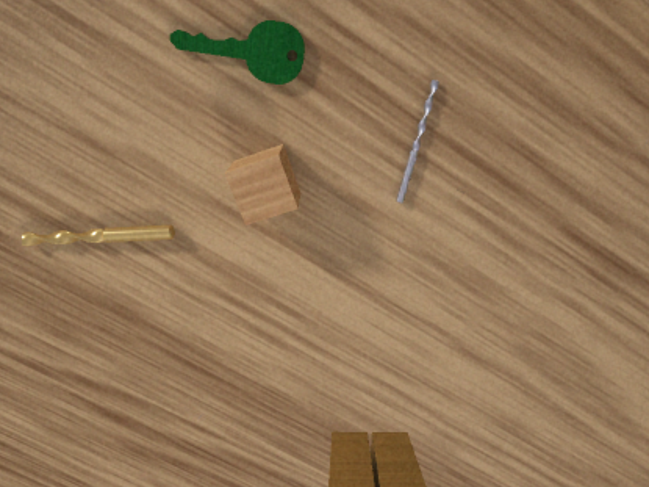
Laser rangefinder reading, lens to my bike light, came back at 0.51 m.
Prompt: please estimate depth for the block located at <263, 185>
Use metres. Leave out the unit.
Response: 0.198

